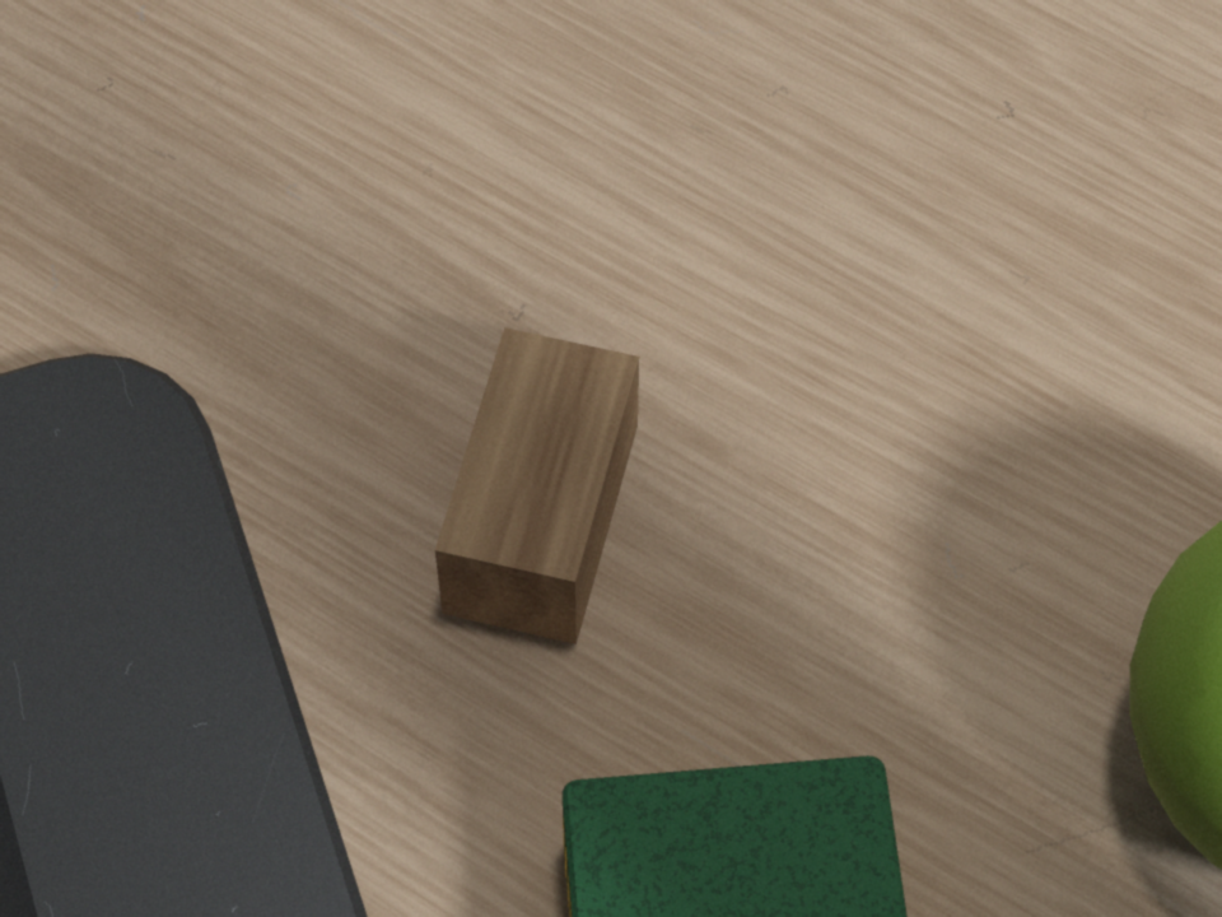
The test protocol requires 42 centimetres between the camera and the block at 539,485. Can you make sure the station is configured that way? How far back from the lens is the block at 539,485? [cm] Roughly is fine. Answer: 52
